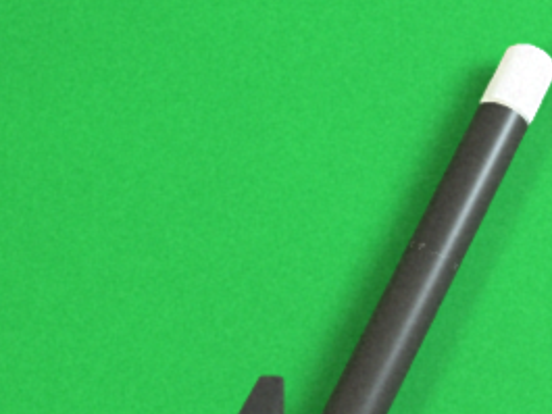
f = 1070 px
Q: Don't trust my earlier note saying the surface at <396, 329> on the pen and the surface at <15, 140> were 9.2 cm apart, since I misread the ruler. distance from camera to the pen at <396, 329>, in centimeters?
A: Estimated at 18.1 cm.
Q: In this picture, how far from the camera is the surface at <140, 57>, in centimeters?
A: 20.9 cm from the camera.
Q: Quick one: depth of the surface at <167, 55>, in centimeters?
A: That's 20.9 cm.
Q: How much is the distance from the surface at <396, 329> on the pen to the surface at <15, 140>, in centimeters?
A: About 7.9 cm, straight-line.
